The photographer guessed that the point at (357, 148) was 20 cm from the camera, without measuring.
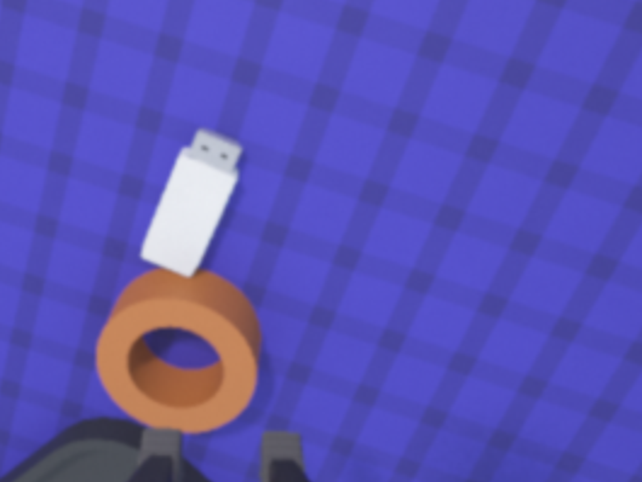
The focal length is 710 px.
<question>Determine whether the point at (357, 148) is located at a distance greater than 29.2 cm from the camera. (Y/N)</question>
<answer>N.</answer>
